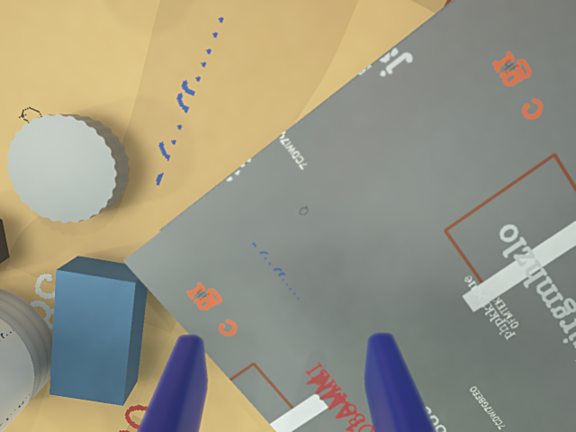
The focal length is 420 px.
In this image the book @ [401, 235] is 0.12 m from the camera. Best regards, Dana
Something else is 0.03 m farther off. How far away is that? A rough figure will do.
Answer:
0.15 m
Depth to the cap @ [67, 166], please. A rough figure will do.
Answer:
0.14 m
